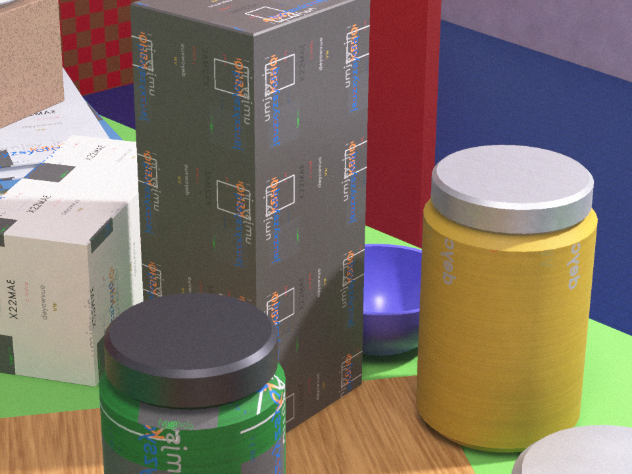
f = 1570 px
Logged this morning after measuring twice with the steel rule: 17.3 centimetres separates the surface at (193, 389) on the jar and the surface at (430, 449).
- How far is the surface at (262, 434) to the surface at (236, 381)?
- Approx. 1.9 centimetres
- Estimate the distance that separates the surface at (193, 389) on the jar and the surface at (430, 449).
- 17.3 centimetres
